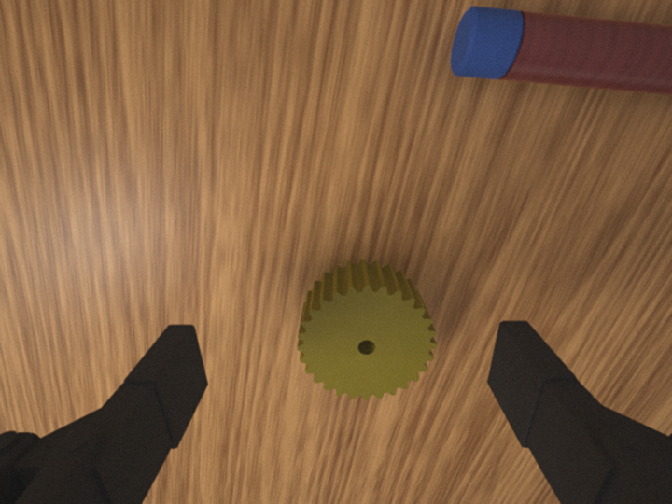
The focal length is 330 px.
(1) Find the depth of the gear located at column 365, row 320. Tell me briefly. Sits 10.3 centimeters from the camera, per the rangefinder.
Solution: The distance between the lens and the gear located at column 365, row 320 is 10.3 centimeters.
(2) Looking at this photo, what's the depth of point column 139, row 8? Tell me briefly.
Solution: In camera coordinates, point column 139, row 8 has a depth of 9 centimeters.
